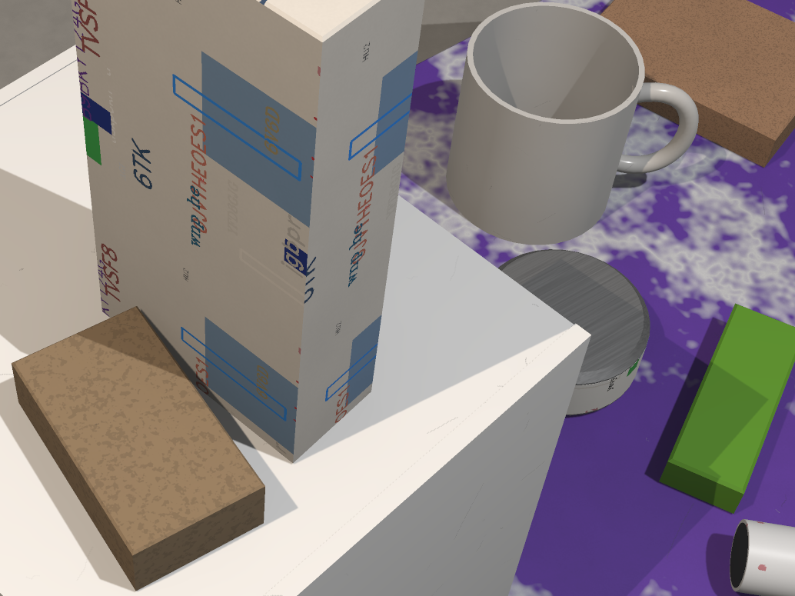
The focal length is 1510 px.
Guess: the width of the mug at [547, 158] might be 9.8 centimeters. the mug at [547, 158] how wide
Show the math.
Depth ≈ 80.9 cm
Edges: (460, 212), (631, 39)
Apparent size = sqrt((631 - 460)^2 + (212 - 39)^2) = 243 px
Actual size = depth * apparent size / focal length = 80.9 * 243 / 1510 = 13.0 cm
